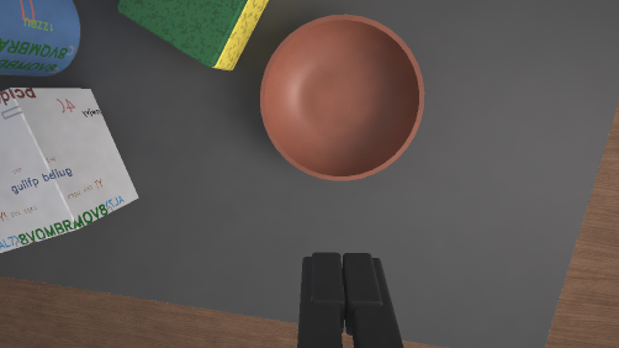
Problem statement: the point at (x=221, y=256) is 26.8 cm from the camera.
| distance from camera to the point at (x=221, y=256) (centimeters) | 26.8 |
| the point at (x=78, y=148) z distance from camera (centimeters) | 21.8 |
